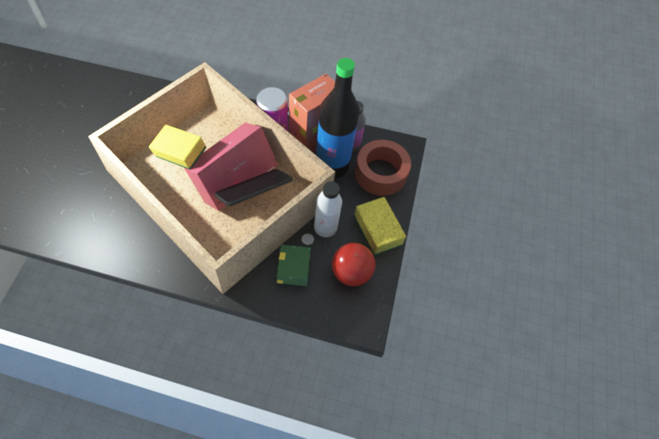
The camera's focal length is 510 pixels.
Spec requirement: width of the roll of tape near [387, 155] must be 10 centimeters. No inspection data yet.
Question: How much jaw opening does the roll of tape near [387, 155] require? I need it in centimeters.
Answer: About 11 centimeters.

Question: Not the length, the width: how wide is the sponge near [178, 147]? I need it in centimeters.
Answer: About 7 centimeters.

